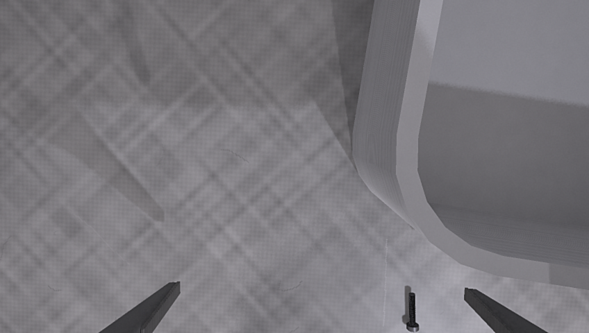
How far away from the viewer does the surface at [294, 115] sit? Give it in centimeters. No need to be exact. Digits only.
17
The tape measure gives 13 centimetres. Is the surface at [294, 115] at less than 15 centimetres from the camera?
yes
